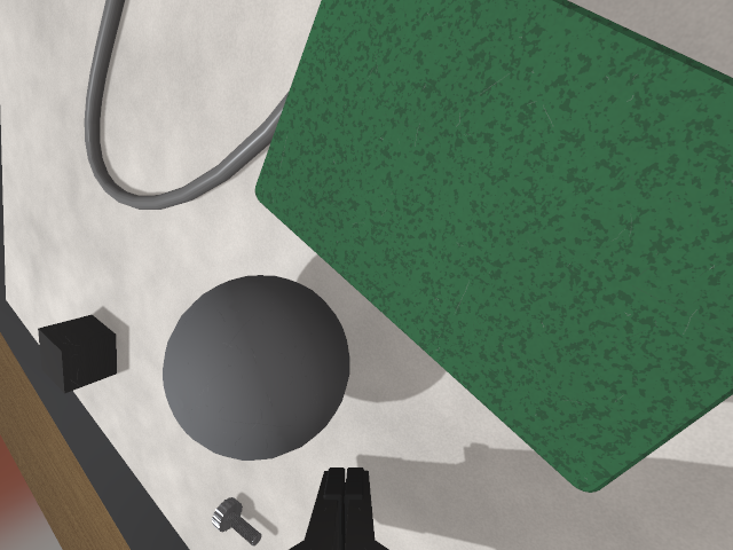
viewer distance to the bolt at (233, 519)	20 cm
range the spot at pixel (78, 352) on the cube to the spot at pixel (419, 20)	25 cm
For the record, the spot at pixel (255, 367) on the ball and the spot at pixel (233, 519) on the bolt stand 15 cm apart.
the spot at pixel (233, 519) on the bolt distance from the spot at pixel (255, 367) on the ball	15 cm
